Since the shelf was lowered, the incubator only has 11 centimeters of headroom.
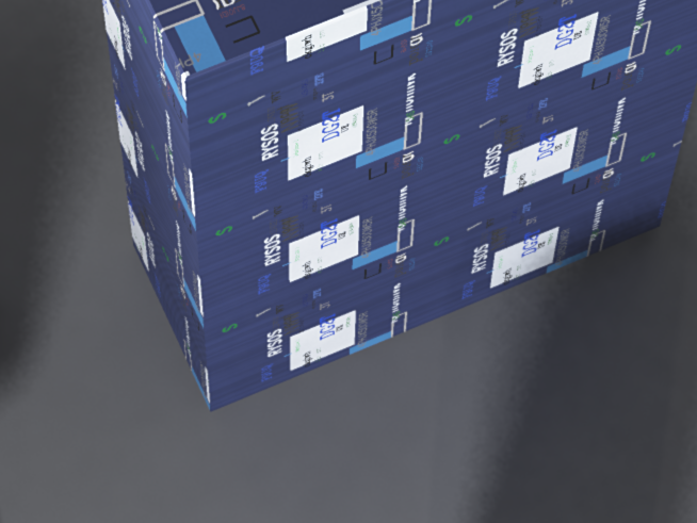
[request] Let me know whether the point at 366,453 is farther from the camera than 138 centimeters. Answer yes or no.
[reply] No
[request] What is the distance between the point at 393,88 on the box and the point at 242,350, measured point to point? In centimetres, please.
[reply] My estimate is 15 centimeters.
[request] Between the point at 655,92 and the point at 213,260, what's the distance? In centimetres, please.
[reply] They're about 14 centimeters apart.
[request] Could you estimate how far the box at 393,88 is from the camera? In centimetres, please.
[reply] The depth is 81 centimeters.
